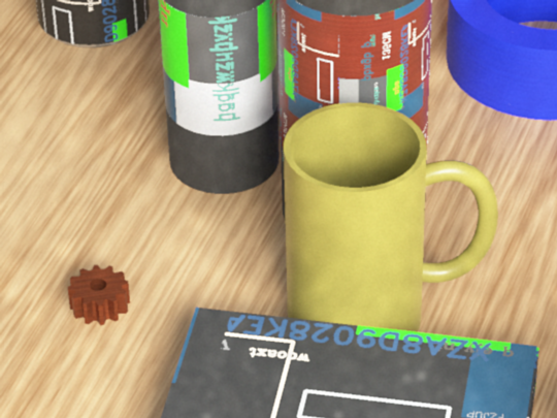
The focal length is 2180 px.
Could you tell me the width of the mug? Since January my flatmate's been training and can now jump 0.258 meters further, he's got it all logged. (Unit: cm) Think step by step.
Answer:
Distance ≈ 104.7 cm
Edge pixels: (286, 217), (497, 217)
Span in pixels = 497 − 286 = 211 px
Actual span = distance × span in pixels / focal length = 104.7 × 211 / 2180 = 10.1 cm
